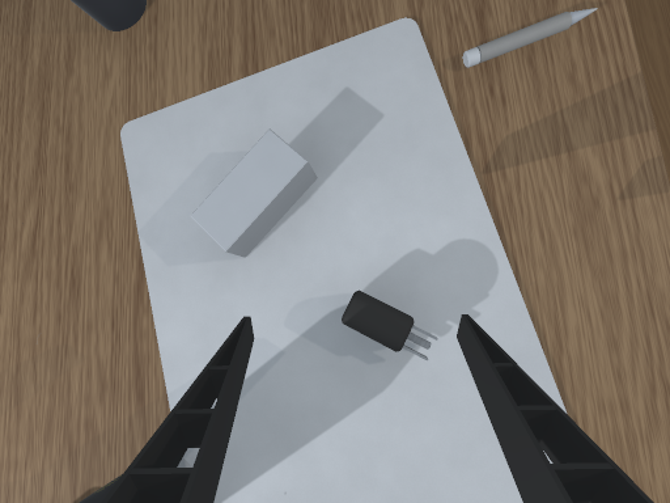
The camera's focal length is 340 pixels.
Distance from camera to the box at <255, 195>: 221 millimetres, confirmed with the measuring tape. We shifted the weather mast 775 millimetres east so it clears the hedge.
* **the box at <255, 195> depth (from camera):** 221 millimetres
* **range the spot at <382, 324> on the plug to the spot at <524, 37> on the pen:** 220 millimetres
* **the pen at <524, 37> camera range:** 235 millimetres
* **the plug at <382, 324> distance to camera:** 203 millimetres
